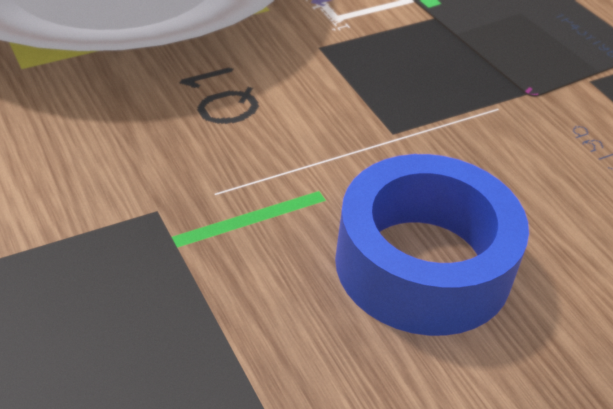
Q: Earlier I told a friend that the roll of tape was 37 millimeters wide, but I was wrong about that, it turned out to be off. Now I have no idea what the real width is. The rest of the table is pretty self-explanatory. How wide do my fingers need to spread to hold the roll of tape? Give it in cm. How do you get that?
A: Distance from the camera: about 22.3 cm
Opposite edges: (338, 232), (522, 257)
Apparent size = sqrt((522 - 338)^2 + (257 - 232)^2) = 186 px
Focal length: about 890 px
Real size = distance from the camera * apparent size / focal length = 22.3 * 186 / 890 = 4.7 cm
